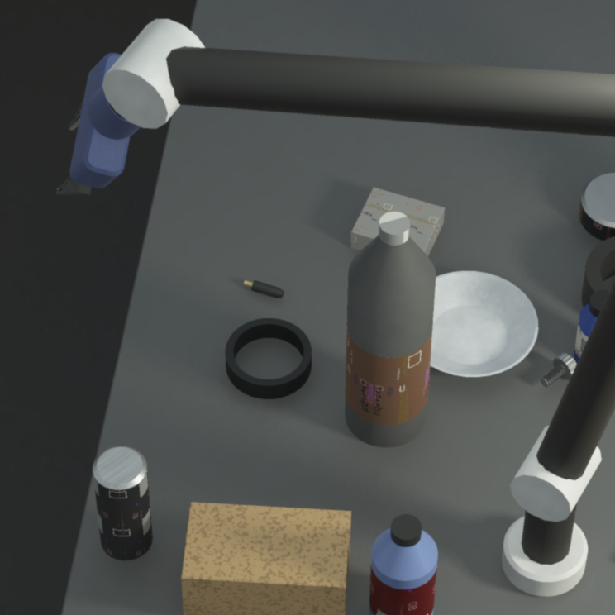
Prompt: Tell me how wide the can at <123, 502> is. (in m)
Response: 0.05 m

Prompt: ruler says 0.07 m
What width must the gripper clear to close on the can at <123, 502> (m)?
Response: 0.07 m

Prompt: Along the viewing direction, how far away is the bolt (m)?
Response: 3.65 m

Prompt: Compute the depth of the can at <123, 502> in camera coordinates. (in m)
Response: 3.33 m

